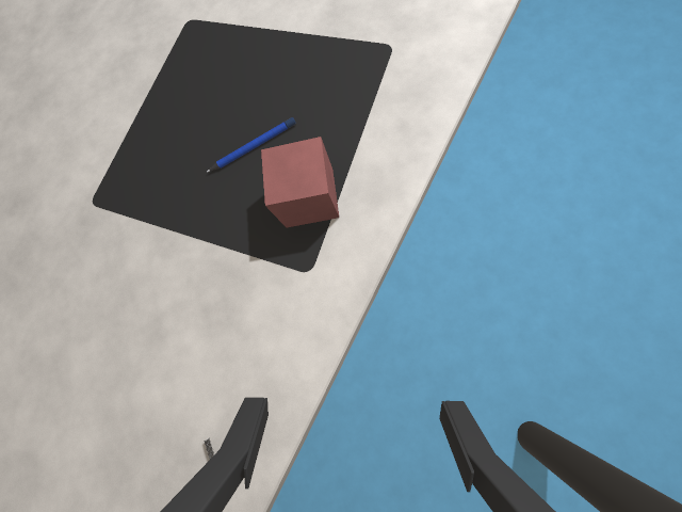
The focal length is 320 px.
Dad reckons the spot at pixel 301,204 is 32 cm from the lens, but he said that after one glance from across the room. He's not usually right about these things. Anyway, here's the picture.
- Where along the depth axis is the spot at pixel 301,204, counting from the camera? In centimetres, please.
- 29 cm
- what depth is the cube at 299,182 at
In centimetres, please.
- 28.4 cm
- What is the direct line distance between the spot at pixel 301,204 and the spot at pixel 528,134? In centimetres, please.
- 129.7 cm
